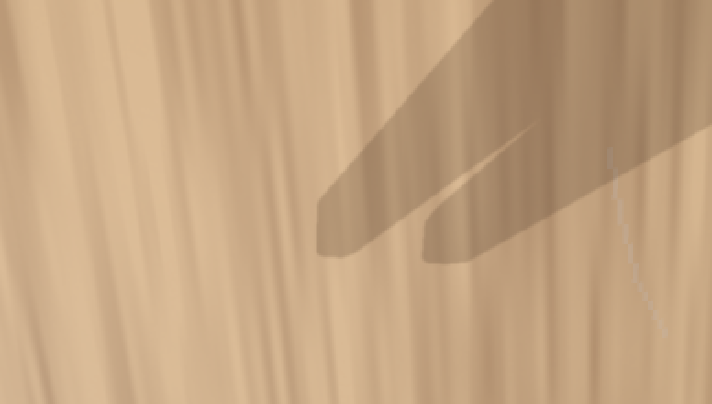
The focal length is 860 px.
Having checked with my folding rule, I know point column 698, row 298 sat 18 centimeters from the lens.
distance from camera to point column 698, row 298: 18 centimeters
